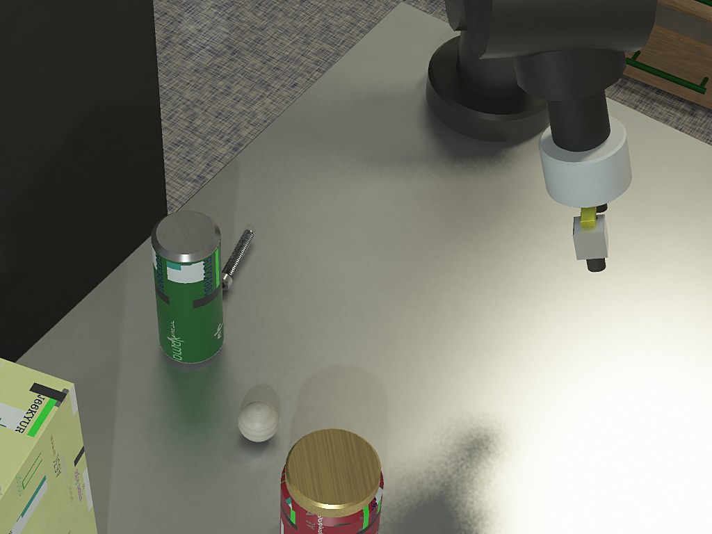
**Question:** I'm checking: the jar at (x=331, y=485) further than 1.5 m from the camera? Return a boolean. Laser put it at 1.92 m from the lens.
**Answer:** true

